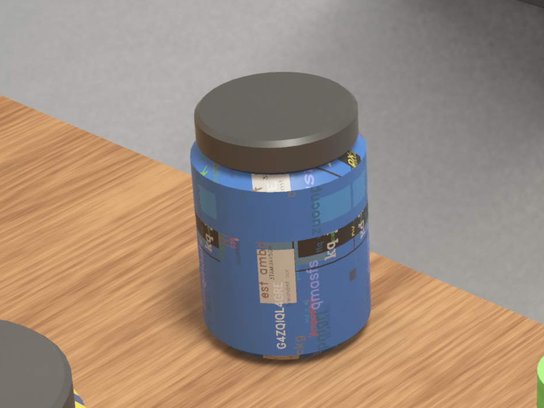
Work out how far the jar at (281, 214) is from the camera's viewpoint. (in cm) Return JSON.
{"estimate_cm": 74.4}

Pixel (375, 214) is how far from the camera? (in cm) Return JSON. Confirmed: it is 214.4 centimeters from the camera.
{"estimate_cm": 214.4}

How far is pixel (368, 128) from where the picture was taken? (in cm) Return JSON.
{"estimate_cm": 233}

